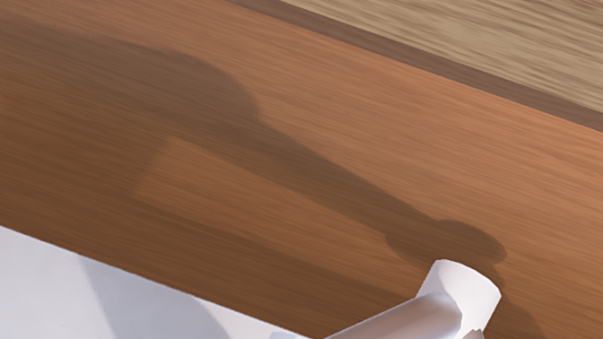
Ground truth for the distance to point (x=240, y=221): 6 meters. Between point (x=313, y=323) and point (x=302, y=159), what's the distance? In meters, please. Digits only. 0.7
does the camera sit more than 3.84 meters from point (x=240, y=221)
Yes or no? yes
